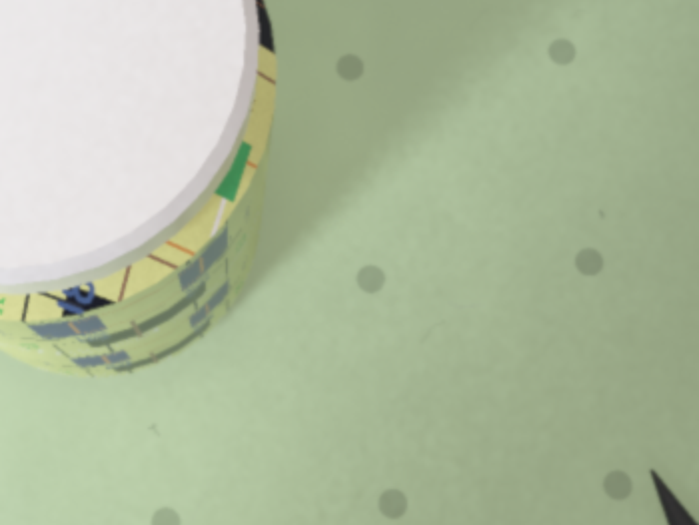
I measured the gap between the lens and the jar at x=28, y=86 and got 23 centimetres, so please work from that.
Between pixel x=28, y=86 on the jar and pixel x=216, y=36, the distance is 3.2 centimetres.
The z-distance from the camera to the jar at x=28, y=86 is 23 centimetres.
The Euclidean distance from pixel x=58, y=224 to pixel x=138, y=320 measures 5.9 centimetres.
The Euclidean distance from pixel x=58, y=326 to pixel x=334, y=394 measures 14.3 centimetres.
